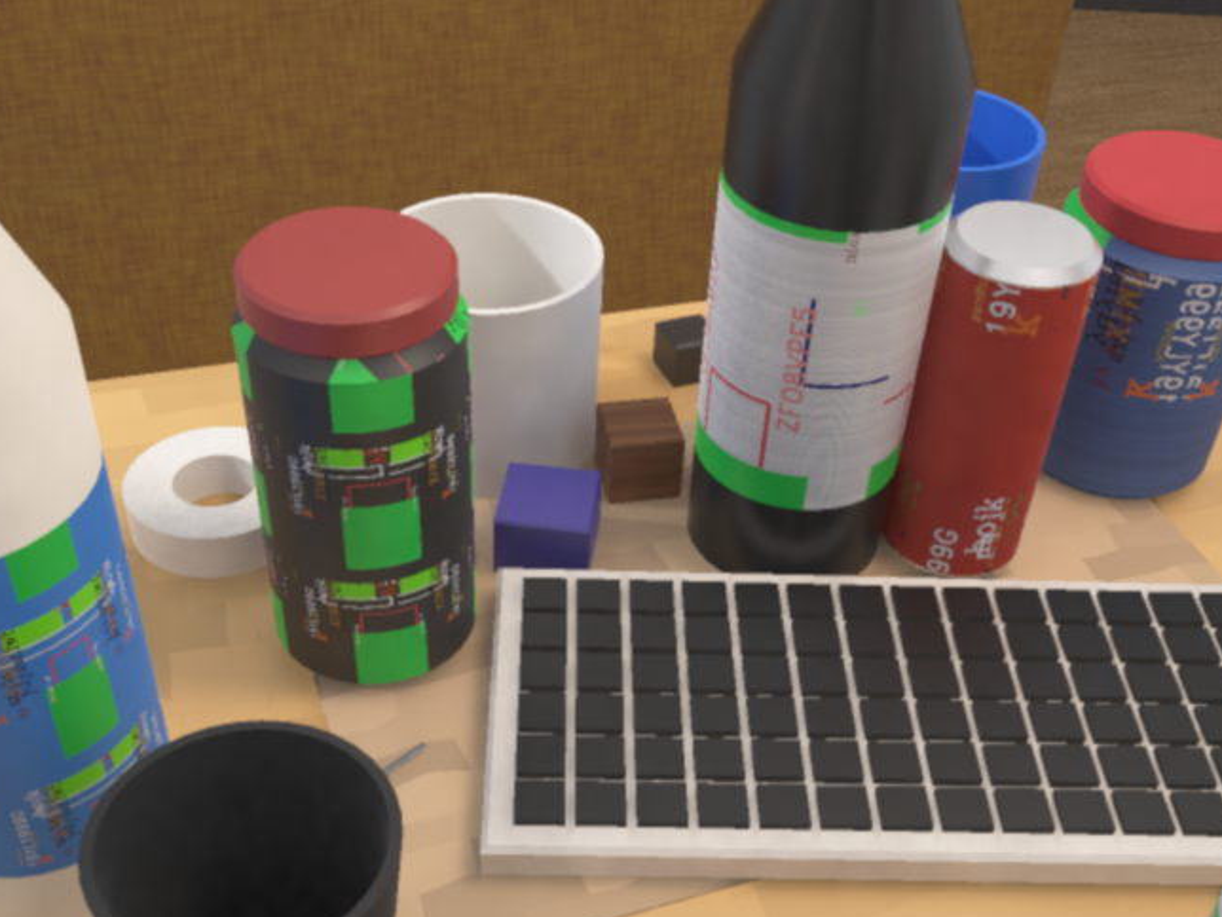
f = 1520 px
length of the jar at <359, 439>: 6.1 inches
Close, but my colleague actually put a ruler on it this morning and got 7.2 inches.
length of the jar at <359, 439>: 7.2 inches
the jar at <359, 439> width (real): 3.1 inches
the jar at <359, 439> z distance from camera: 20.8 inches
